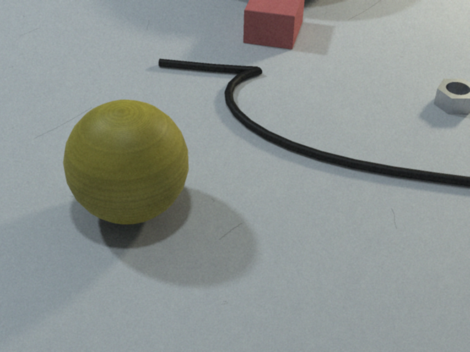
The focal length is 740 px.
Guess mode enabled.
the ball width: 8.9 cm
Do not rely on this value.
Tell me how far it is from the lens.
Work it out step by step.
Real span ≈ 7.1 cm
Edges: (82, 205), (170, 117)
Span in pixels = √((170 - 82)² + (205 - 117)²) = 124 px
Distance from the camera = focal length × real span / span in pixels = 740 × 7.1 / 124 = 42.4 cm
